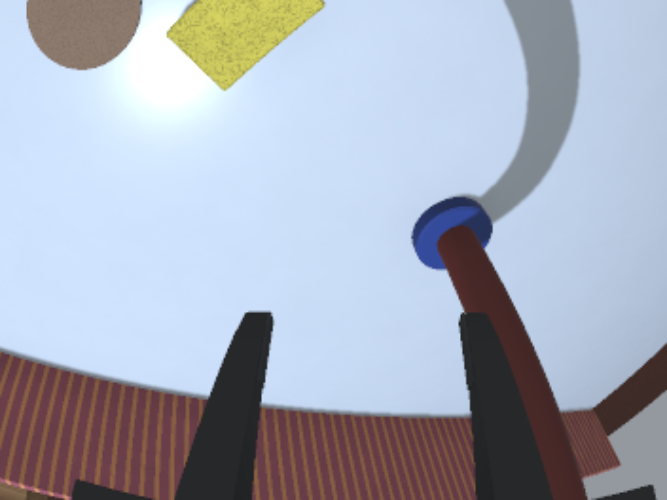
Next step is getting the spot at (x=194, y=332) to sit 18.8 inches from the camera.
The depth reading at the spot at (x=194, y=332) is 20.5 inches.
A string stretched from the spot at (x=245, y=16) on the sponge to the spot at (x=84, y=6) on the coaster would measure 5.3 inches.
